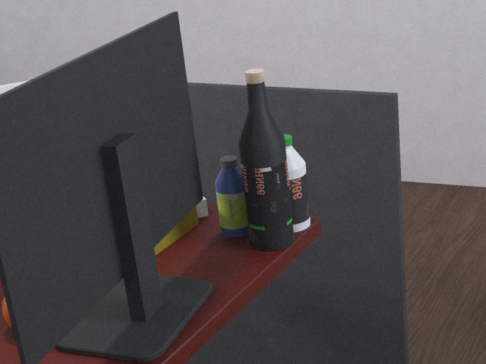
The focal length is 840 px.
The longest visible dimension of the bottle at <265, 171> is 31 cm.
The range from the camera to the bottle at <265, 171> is 135 cm.
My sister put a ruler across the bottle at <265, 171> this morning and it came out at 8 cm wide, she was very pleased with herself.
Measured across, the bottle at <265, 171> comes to 8 cm.
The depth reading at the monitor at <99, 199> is 121 cm.
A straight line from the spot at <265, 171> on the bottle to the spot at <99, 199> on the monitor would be 34 cm long.
